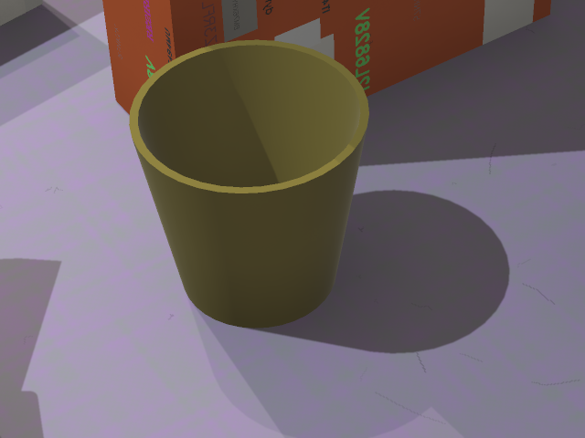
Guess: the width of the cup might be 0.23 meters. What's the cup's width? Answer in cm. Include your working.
Distance ≈ 57.5 cm
Edges: (159, 214), (363, 144)
Apparent size = √((363 - 159)² + (214 - 144)²) = 216 px
Focal length ≈ 1700 px
Real size = distance · apparent size / focal length = 57.5 · 216 / 1700 = 7.3 cm
